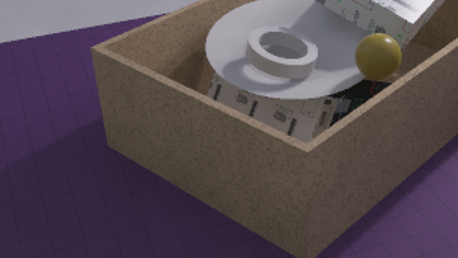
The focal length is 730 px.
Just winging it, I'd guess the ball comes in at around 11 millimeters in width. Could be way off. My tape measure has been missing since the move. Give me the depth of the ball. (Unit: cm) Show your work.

Physical size ≈ 6.3 cm
Edge pixels: (356, 56), (401, 56)
Size in the image = 401 − 356 = 45 px
Depth = focal length × physical size / size in the image = 730 × 6.3 / 45 = 102.2 cm
